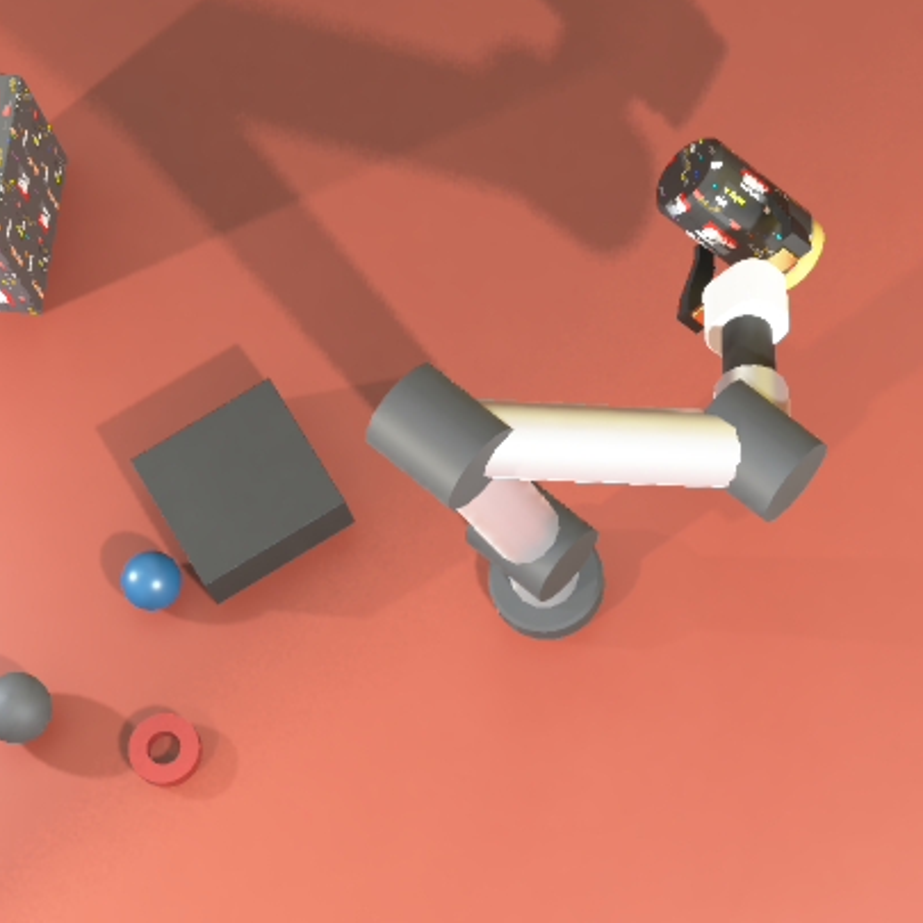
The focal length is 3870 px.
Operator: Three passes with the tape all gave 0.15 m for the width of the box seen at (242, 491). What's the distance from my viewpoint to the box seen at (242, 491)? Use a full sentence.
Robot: The z-distance from the camera to the box seen at (242, 491) is 3.66 m.
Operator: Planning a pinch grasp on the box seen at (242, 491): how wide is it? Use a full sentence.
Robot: The span of the box seen at (242, 491) from edge to edge is 0.15 m.
